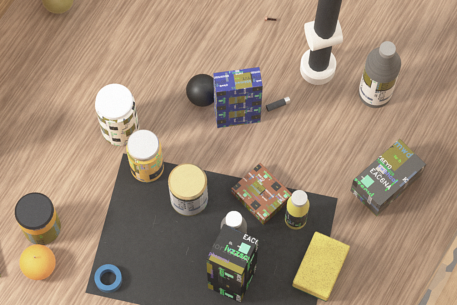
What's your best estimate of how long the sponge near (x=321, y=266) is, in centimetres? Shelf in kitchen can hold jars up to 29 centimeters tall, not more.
12 centimeters.

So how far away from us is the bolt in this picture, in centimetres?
252 centimeters.

